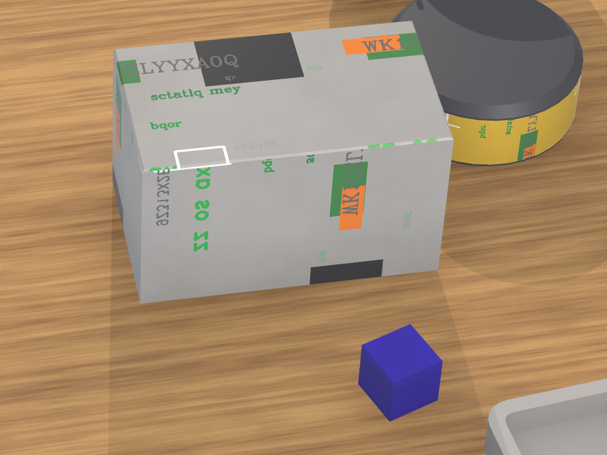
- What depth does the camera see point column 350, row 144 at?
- 1103 mm
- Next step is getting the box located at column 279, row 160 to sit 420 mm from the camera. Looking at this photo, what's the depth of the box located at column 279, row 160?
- 1098 mm
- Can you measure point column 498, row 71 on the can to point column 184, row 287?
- 168 mm
